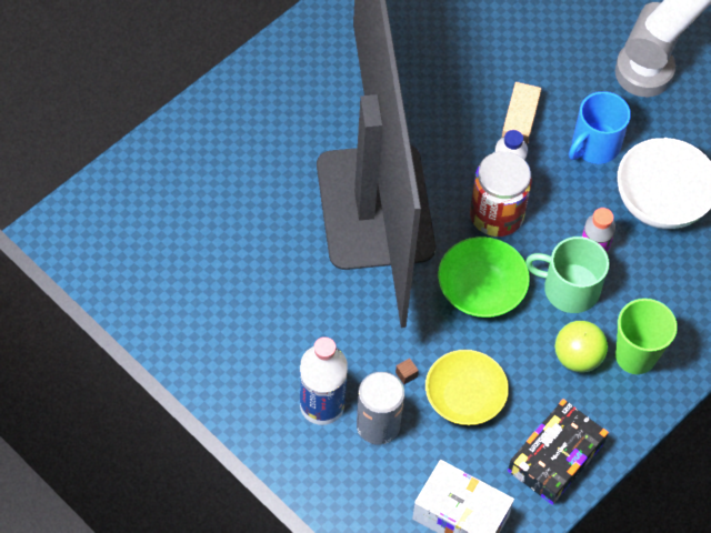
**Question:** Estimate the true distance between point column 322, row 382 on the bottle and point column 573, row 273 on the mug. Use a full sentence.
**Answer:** The distance from point column 322, row 382 on the bottle to point column 573, row 273 on the mug is 0.49 m.

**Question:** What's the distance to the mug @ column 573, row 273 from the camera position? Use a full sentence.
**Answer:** In camera coordinates, the mug @ column 573, row 273 has a depth of 3.01 m.

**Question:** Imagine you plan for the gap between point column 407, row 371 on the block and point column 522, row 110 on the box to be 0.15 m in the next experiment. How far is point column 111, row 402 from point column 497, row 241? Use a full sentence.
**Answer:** From point column 111, row 402 to point column 497, row 241 it is 0.67 m.

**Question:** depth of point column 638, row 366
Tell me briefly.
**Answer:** The depth of point column 638, row 366 is 2.9 m.

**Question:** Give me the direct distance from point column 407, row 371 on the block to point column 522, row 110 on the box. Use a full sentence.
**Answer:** The straight-line distance between point column 407, row 371 on the block and point column 522, row 110 on the box is 0.5 m.

